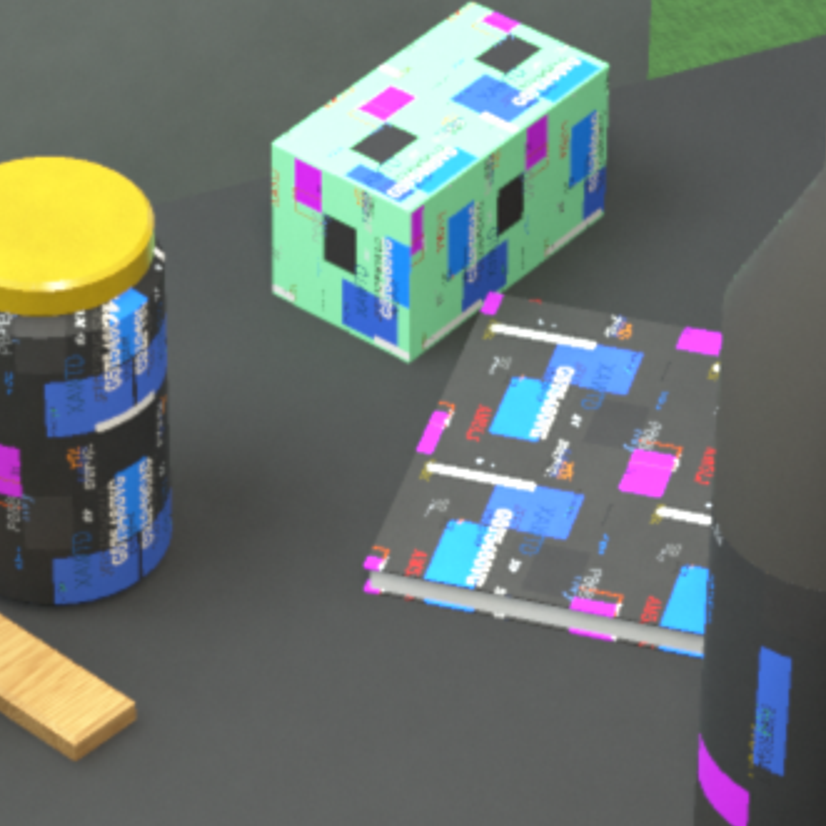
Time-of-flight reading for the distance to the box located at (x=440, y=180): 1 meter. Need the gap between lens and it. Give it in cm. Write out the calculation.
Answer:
Depth = 100.0 cm (given)
No estimate is needed, so the answer is 100.0 cm.
